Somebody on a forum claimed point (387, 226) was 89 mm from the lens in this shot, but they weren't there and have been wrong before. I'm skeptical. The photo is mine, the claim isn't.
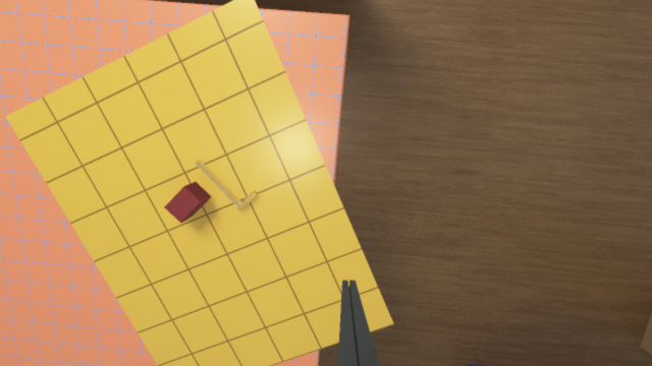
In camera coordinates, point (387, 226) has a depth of 1069 mm.
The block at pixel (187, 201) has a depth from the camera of 340 mm.
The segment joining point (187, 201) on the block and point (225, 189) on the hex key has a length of 44 mm.
